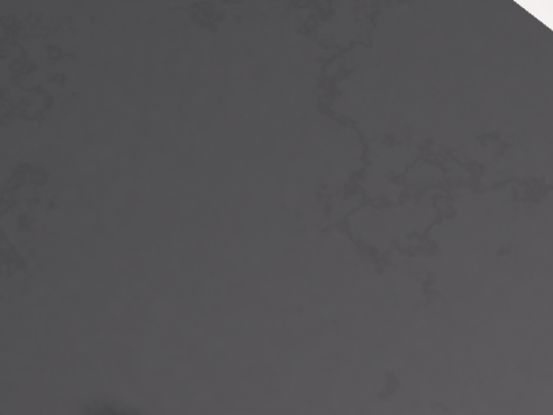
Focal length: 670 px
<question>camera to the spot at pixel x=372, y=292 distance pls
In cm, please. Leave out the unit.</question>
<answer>27.9</answer>
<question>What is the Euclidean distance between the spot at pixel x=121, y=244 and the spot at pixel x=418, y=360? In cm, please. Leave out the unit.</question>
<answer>13.2</answer>
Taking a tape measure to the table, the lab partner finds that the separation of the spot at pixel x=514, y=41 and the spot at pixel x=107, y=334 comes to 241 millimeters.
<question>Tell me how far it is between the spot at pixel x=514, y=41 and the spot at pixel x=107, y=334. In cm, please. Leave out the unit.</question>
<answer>24.1</answer>
